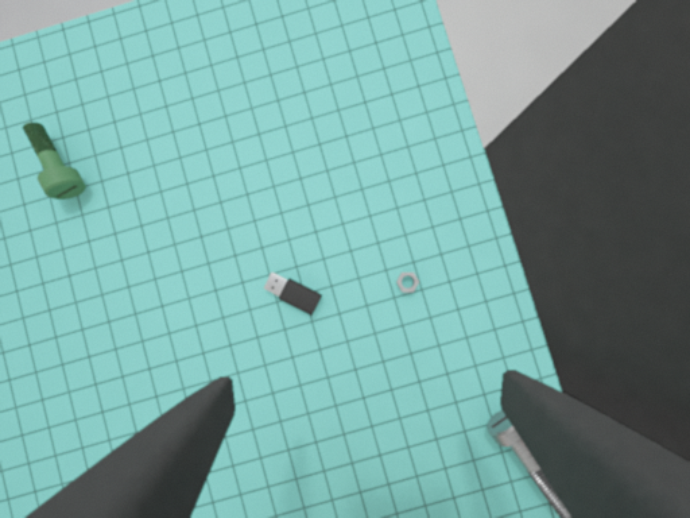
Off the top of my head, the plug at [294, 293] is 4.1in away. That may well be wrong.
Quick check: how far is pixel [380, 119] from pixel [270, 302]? Approximately 5.8in
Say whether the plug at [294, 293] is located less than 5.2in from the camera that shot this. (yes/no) No
